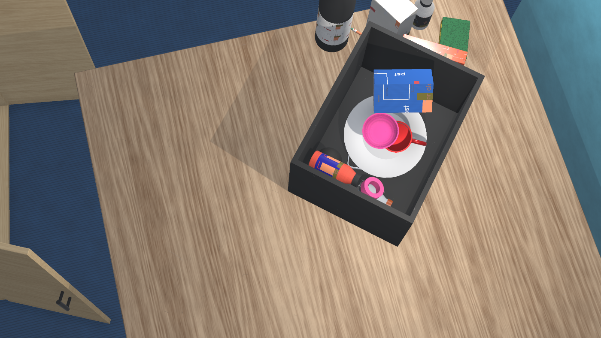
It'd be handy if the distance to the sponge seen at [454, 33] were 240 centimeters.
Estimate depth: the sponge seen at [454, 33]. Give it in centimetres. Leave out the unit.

220

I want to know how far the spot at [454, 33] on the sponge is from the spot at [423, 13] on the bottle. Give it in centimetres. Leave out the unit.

11

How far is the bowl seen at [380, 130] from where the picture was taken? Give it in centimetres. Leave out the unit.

197

